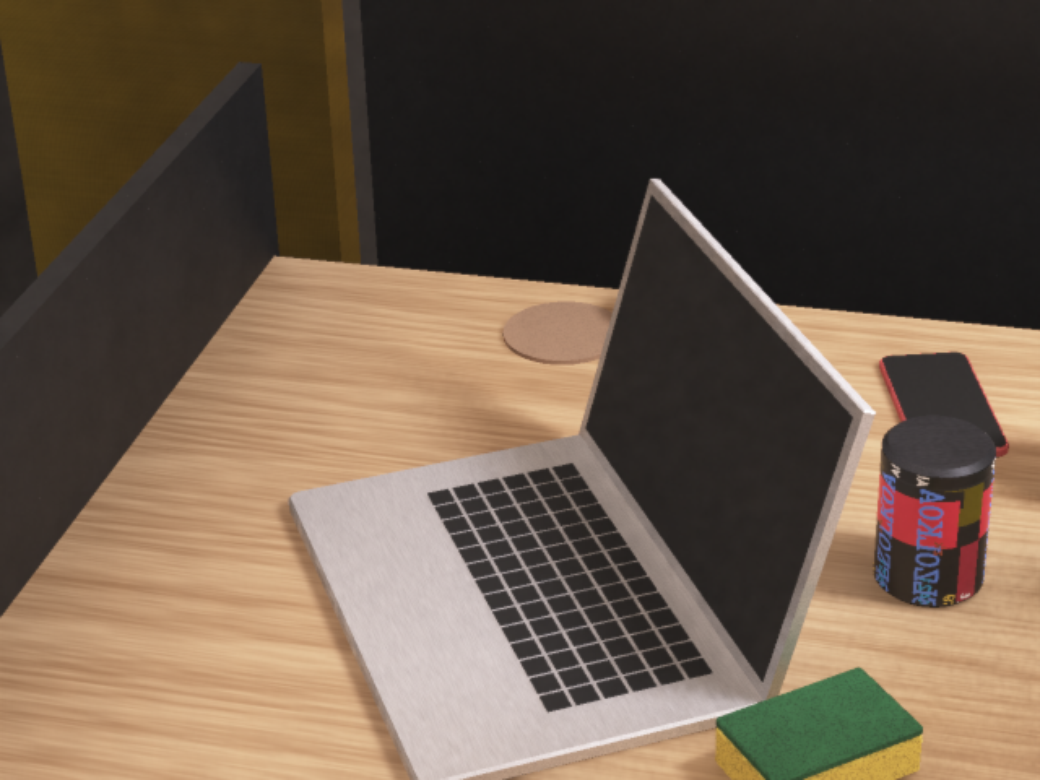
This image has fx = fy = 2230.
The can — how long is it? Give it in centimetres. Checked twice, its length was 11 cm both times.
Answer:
11 cm
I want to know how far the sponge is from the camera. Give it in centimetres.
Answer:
115 cm
